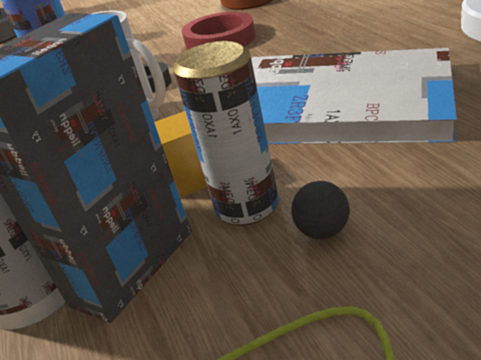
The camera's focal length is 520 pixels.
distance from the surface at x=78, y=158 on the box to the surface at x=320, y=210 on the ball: 157 mm
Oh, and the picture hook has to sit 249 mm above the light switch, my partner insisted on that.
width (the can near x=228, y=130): 51 mm
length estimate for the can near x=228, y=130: 137 mm
